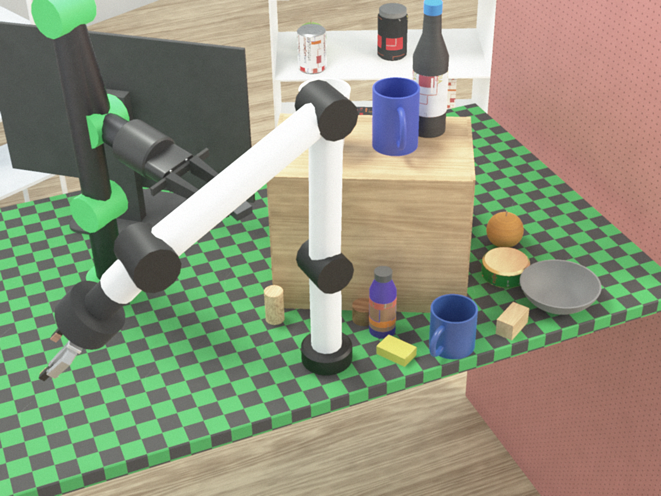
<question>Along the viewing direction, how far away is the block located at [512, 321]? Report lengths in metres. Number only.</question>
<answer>1.8</answer>
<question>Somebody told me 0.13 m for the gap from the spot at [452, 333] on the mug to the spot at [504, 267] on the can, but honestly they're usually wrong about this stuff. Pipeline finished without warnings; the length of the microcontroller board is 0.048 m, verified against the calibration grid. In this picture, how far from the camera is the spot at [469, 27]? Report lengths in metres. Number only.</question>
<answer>5.12</answer>
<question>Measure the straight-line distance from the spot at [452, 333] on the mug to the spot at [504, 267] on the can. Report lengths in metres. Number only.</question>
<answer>0.23</answer>
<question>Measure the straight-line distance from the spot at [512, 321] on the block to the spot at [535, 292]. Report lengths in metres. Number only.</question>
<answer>0.12</answer>
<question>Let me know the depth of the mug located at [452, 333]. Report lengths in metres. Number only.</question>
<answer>1.74</answer>
